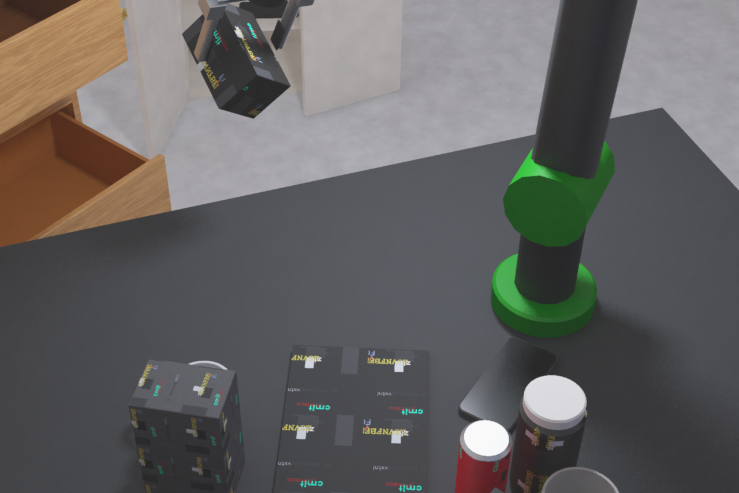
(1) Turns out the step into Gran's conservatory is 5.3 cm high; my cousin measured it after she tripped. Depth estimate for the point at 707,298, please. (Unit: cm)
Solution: I'd estimate 152.1 cm.
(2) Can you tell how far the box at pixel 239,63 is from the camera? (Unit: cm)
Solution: 144.7 cm, roughly.
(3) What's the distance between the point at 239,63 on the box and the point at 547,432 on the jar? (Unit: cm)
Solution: About 59.8 cm, straight-line.
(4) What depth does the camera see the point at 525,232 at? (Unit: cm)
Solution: It's about 137.8 cm away.
